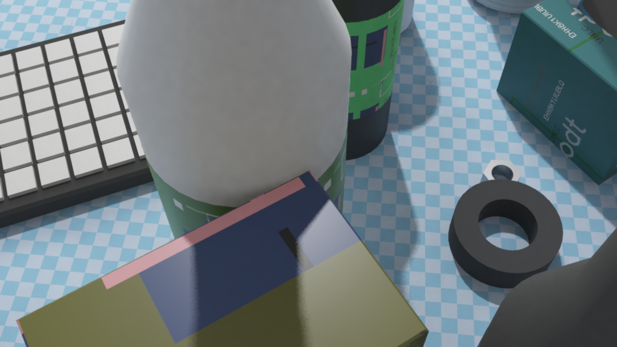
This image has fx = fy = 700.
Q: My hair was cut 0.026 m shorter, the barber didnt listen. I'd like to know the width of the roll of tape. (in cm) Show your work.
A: Depth ≈ 37.8 cm
Edges: (455, 207), (553, 259)
Apparent size = √((553 − 455)² + (259 − 207)²) = 111 px
Physical size = depth × apparent size / focal length = 37.8 × 111 / 700 = 6.0 cm
